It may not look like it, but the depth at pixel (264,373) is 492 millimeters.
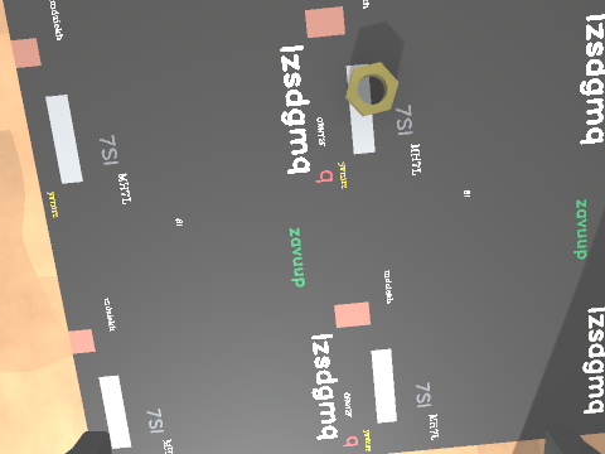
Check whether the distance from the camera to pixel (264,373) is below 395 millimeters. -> no
